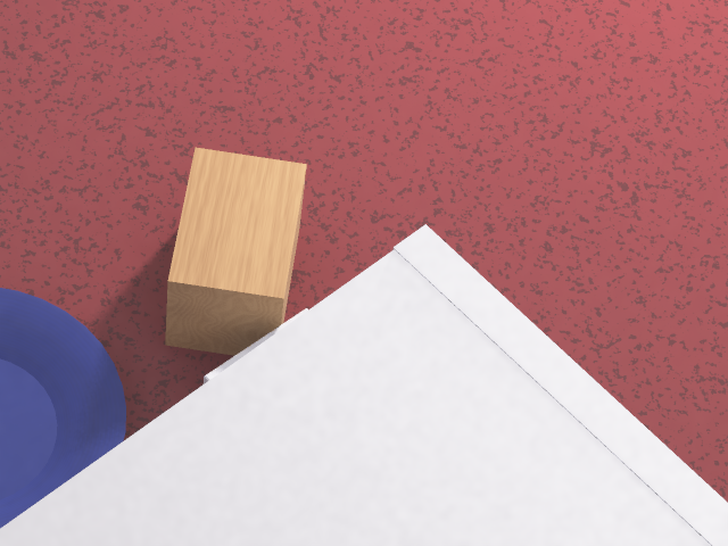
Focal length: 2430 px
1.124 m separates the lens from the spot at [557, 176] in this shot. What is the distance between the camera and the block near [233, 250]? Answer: 1.024 m
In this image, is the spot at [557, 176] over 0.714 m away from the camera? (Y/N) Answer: Y
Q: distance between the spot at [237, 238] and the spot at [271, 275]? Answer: 0.024 m
